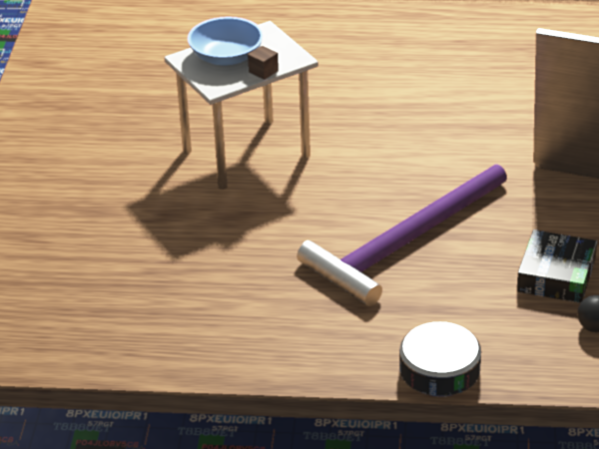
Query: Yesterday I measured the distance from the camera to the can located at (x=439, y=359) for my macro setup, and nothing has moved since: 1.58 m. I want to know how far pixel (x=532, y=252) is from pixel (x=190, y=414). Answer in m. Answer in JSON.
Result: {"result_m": 0.79}
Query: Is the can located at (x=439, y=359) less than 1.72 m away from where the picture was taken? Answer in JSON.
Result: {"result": true}
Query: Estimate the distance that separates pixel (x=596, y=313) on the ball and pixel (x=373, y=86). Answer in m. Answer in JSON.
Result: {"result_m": 0.48}
